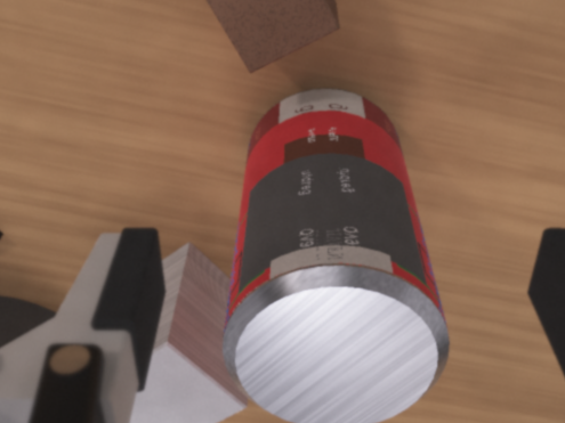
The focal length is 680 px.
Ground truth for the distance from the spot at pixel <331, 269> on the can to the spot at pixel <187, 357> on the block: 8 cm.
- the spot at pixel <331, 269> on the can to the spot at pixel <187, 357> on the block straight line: 8 cm.
